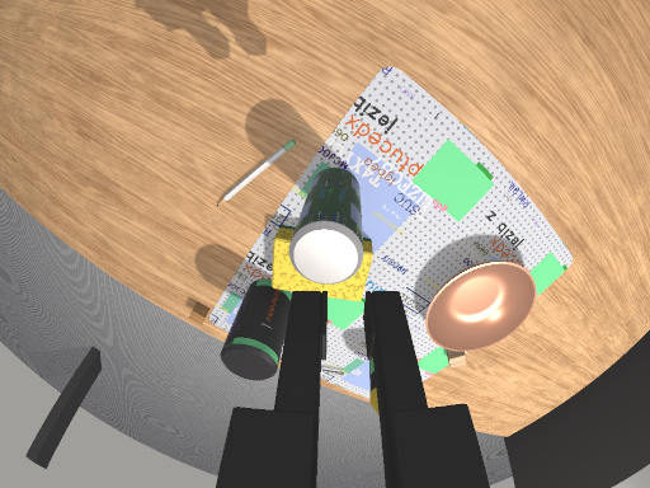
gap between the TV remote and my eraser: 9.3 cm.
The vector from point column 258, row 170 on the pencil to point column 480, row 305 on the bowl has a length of 34.7 cm.
